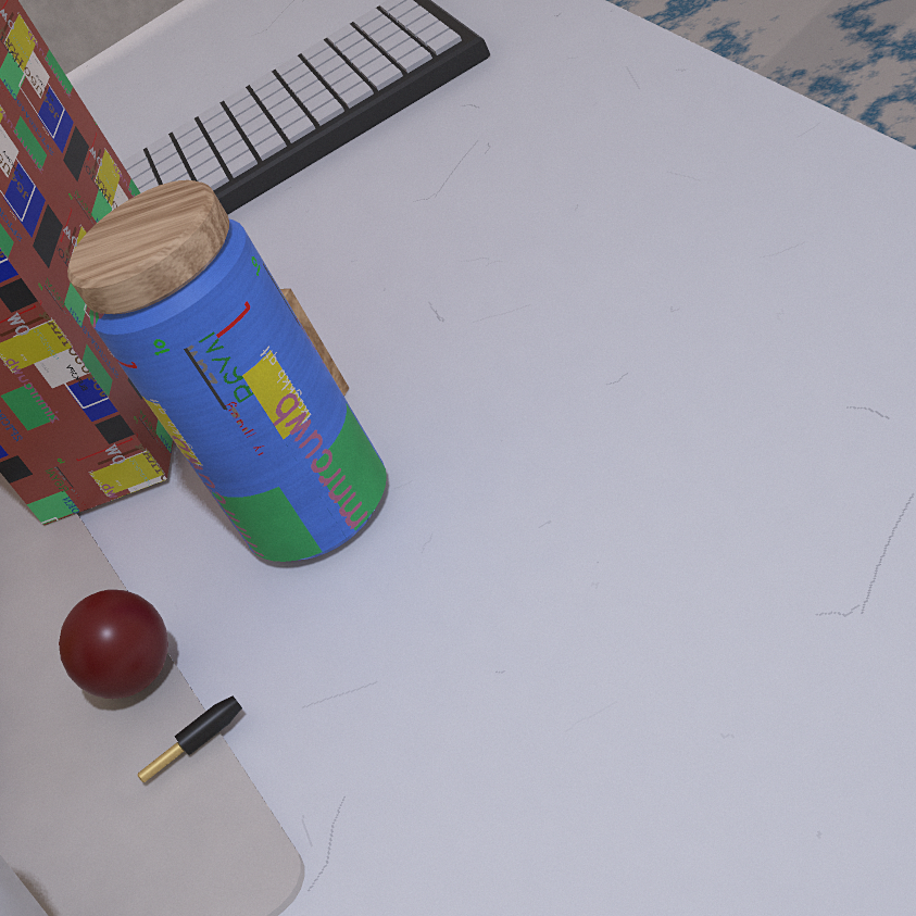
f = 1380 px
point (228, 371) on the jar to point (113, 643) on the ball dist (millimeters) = 105
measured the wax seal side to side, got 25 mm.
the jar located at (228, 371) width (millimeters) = 60
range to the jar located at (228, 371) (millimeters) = 467
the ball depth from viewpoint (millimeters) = 487
